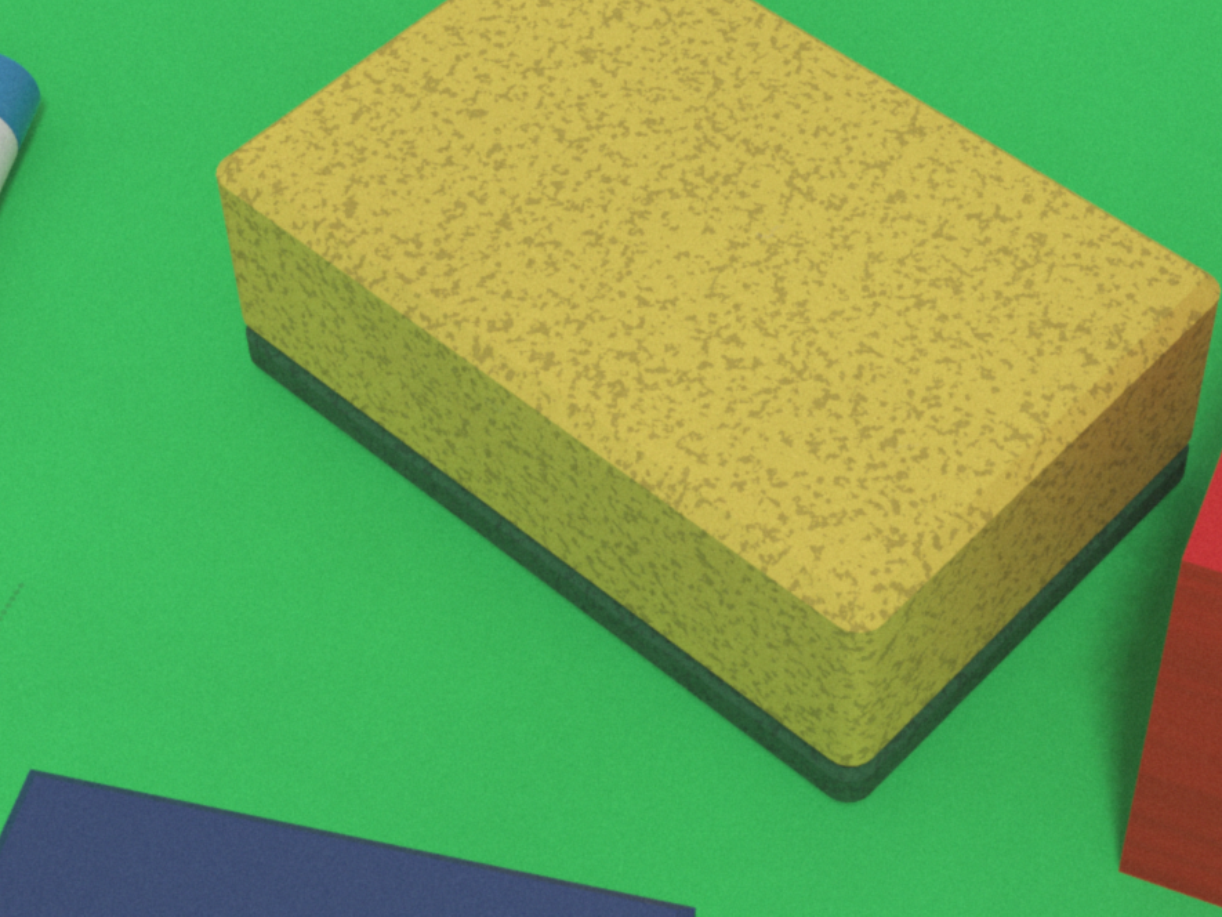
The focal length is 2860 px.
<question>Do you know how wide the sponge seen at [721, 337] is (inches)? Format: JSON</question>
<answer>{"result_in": 2.6}</answer>
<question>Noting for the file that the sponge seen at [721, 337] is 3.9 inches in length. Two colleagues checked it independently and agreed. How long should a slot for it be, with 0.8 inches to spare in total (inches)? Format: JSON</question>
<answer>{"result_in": 4.7}</answer>
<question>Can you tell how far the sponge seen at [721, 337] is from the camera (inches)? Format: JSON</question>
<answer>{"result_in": 11.7}</answer>
